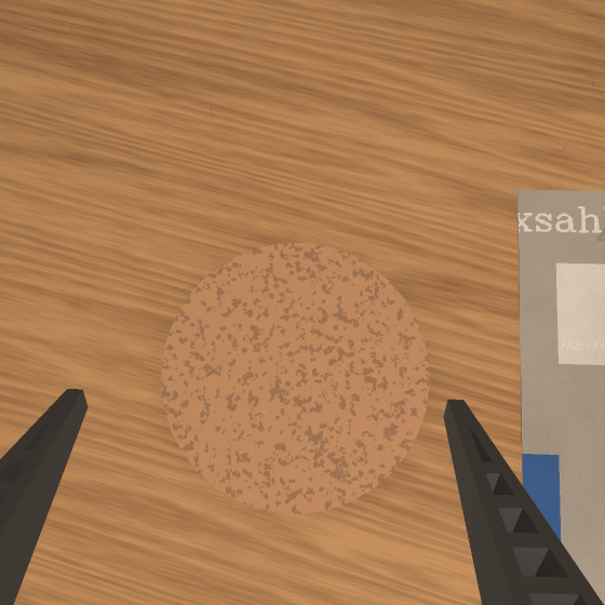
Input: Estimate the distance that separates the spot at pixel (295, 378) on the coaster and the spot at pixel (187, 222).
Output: Approximately 7.5 cm.
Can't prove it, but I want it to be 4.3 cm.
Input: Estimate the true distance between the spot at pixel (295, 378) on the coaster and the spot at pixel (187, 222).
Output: Approximately 7.5 cm.
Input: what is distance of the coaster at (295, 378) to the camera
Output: Approximately 20.7 cm.
